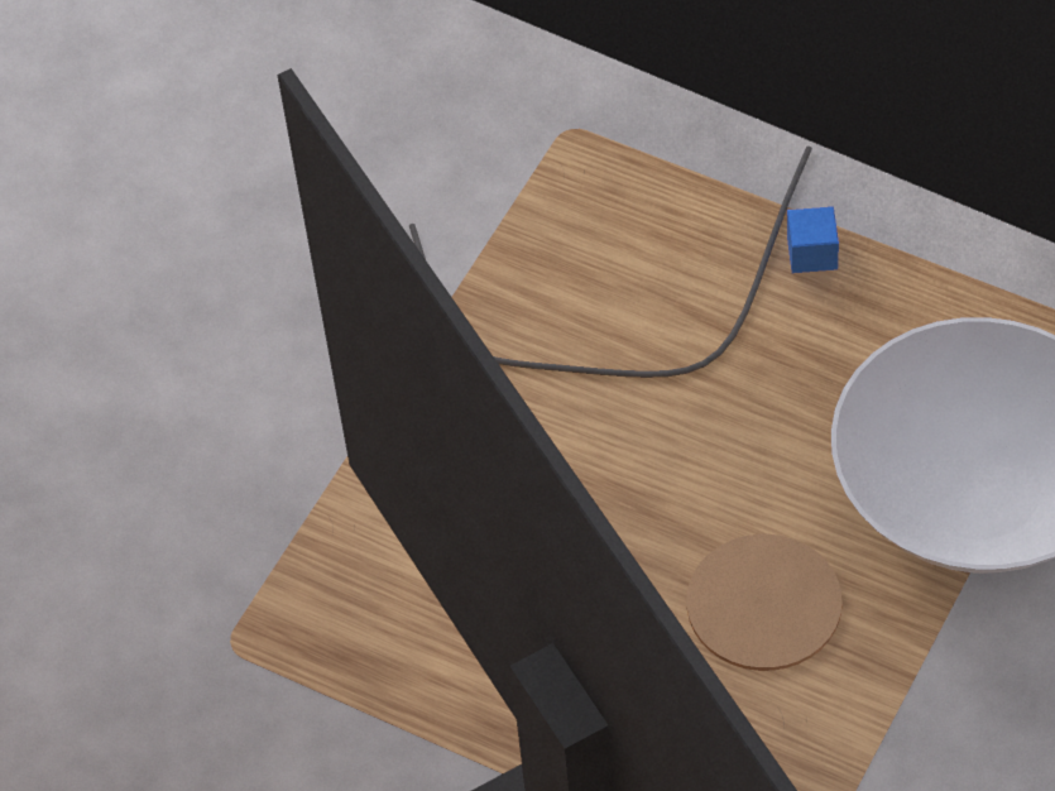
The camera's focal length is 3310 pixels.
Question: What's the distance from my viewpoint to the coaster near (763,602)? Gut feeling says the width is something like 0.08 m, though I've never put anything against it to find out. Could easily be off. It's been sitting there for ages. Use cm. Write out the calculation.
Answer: Actual span ≈ 9.2 cm
Edge pixels: (687, 602), (840, 602)
Span in the image = 840 − 687 = 153 px
Depth = focal length × actual span / span in the image = 3310 × 9.2 / 153 = 199.0 cm
